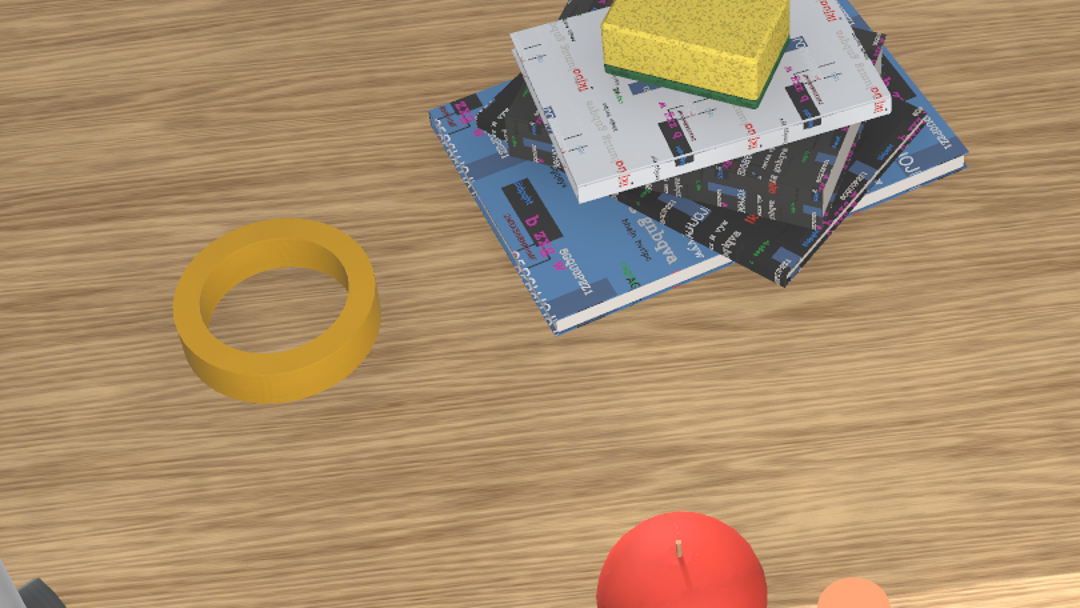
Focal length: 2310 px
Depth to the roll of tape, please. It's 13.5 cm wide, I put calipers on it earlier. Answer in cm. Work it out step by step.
True size = 13.5 cm, as given
Opposite edges: (180, 340), (375, 280)
Size in pixels = sqrt((375 - 180)**2 + (340 - 280)**2) = 204 px
Depth = focal length * true size / size in pixels = 2310 * 13.5 / 204 = 152.9 cm
